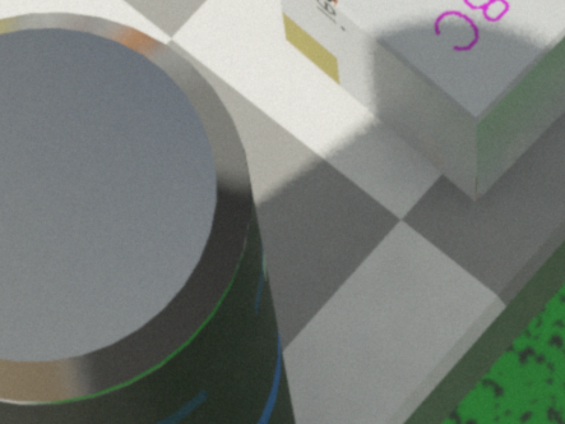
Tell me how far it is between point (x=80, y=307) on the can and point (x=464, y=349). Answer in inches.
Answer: 5.9 inches.
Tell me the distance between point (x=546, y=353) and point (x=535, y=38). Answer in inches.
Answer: 31.9 inches.
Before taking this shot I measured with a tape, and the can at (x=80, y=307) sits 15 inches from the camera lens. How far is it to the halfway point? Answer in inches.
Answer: 7.5 inches.
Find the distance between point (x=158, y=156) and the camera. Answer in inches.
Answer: 15.3 inches.
